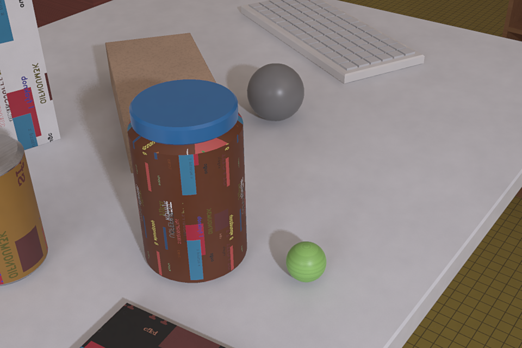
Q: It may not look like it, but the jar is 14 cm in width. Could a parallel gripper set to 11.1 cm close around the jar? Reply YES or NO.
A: NO
